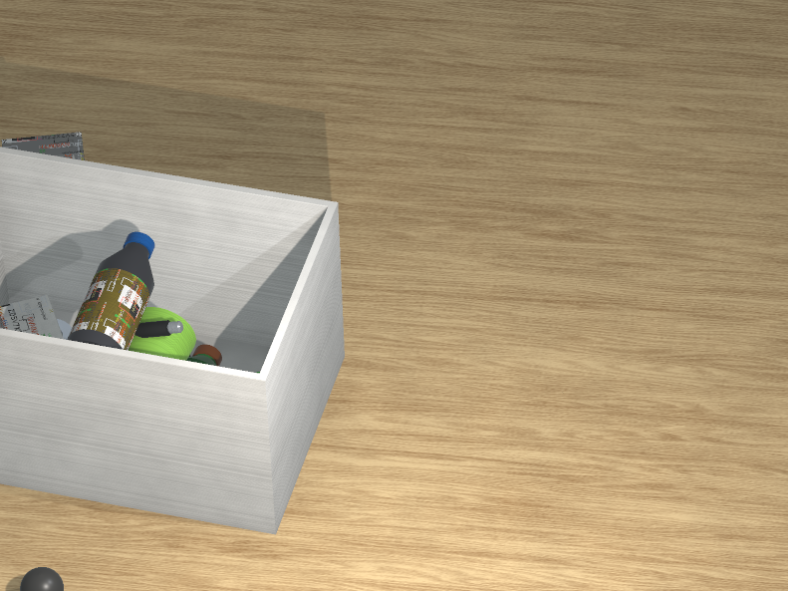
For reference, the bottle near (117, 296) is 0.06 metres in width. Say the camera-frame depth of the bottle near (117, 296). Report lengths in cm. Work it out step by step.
Actual size = 6.0 cm (as stated)
Opposite edges: (93, 281), (146, 303)
Apparent size = √((146 − 93)² + (303 − 281)²) = 57 px
Focal length ≈ 3190 px
Distance = focal length × actual size / apparent size = 3190 × 6.0 / 57 = 335.8 cm
